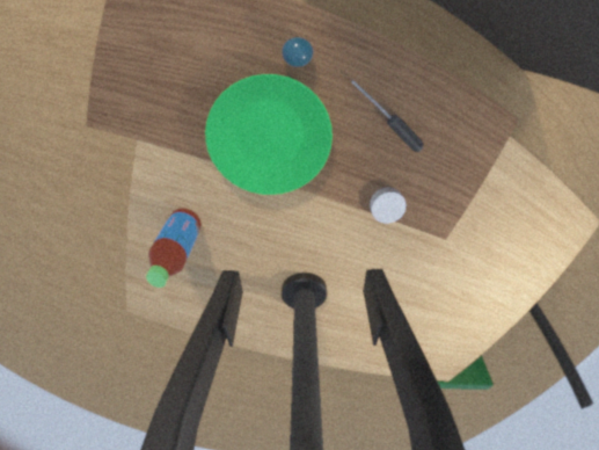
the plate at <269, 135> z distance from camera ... 42.4 centimeters
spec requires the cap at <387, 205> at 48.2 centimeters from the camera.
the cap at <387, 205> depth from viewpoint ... 47.2 centimeters
